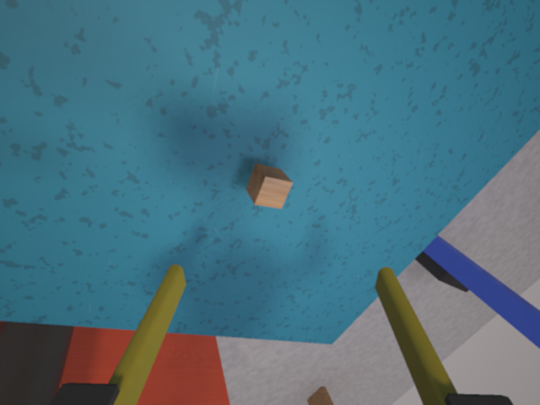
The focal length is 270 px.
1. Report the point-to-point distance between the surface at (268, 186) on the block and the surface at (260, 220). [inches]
About 2.2 inches.
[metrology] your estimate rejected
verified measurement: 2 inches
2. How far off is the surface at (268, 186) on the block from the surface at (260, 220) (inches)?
2 inches, as you mentioned.
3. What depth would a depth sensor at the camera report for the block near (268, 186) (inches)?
The depth is 7.4 inches.
